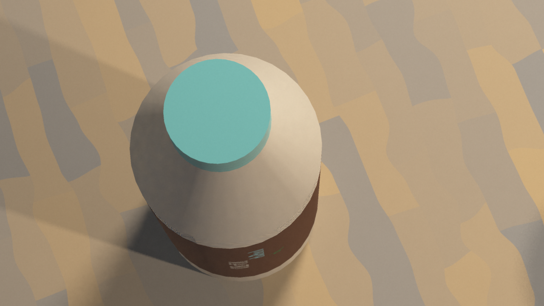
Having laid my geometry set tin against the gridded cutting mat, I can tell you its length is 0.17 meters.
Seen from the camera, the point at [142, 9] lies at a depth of 0.59 meters.
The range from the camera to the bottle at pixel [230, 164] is 0.41 meters.
